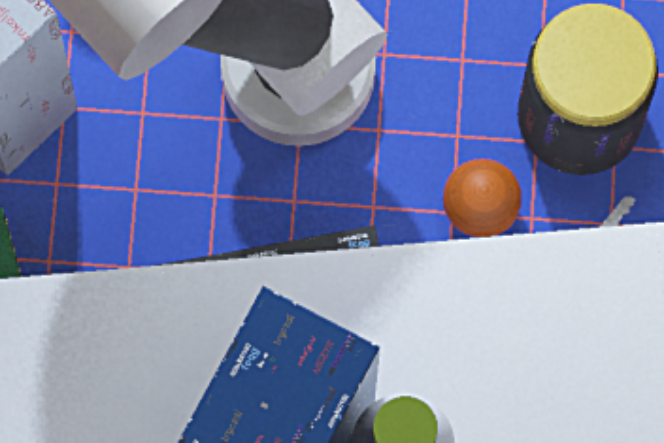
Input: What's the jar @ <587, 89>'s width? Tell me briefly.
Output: I'd estimate 0.07 m.
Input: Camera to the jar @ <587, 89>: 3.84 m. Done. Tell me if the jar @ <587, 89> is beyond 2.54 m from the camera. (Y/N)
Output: Y
